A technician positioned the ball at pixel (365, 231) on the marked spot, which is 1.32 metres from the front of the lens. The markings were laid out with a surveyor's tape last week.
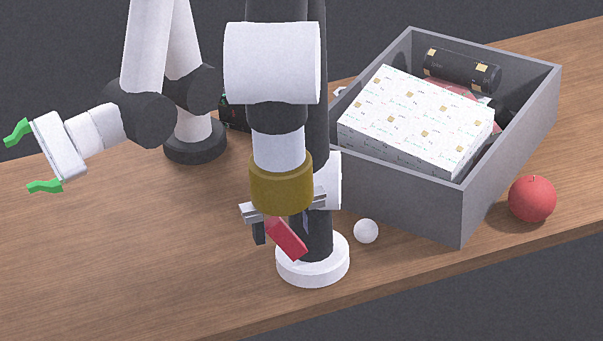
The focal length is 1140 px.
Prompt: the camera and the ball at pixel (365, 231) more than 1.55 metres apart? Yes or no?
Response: no

